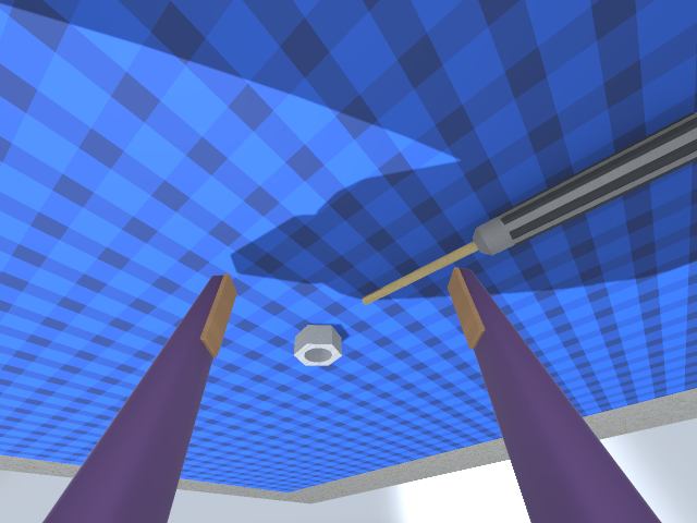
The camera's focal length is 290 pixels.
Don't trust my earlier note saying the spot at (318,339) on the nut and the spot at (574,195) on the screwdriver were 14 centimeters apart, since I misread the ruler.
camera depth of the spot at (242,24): 6.1 centimeters.
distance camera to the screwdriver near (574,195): 8.4 centimeters.
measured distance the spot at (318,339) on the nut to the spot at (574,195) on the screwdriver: 10.5 centimeters.
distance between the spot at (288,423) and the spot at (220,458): 10.8 centimeters.
